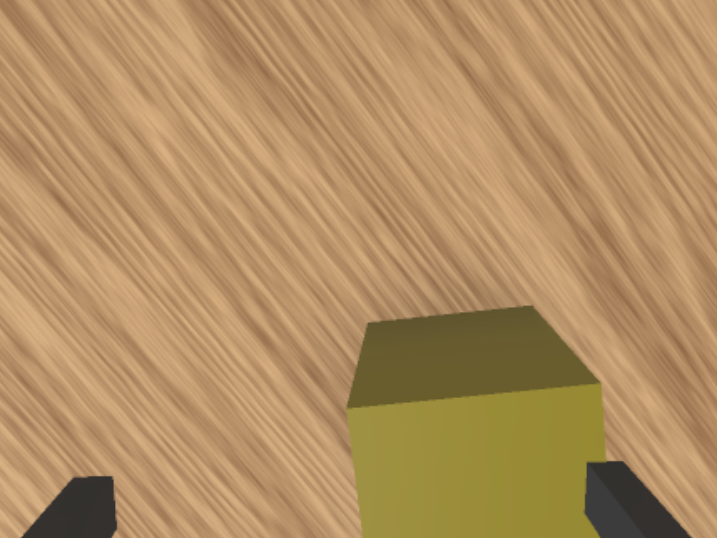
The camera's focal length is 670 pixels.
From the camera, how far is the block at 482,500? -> 6.1 in
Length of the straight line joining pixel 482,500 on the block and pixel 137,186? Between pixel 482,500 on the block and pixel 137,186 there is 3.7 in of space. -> 3.7 in
